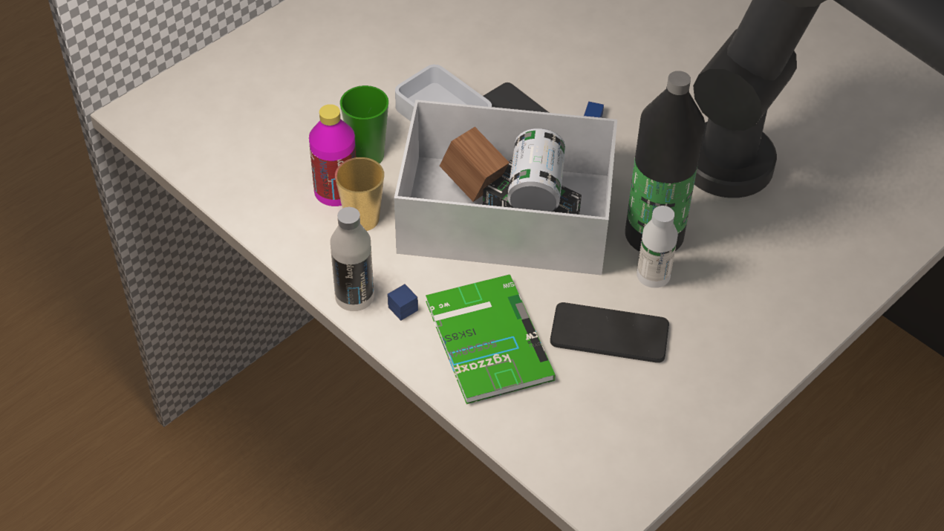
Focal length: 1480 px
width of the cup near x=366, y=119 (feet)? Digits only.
0.2
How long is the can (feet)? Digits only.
0.4
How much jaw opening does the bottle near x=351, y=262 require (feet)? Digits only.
0.2
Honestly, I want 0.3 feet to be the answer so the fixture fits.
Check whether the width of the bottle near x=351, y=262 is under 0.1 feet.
no
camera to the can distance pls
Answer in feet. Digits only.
6.8
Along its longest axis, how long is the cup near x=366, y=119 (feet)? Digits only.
0.4
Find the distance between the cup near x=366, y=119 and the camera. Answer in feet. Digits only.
7.2
